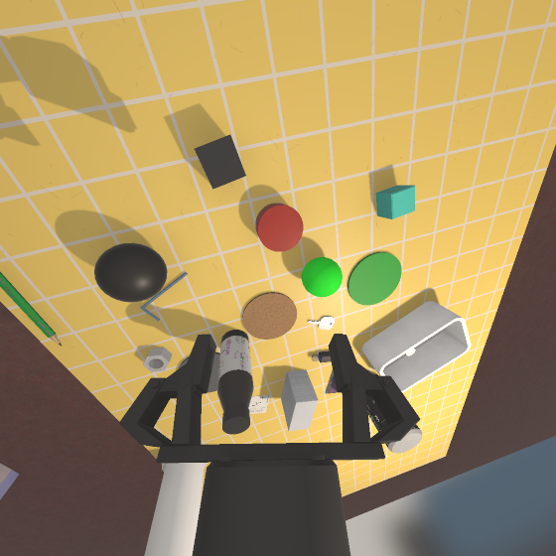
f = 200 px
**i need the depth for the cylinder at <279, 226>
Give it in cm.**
24.7 centimetres.

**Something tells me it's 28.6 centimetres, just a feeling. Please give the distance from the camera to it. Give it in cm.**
24.7 centimetres.

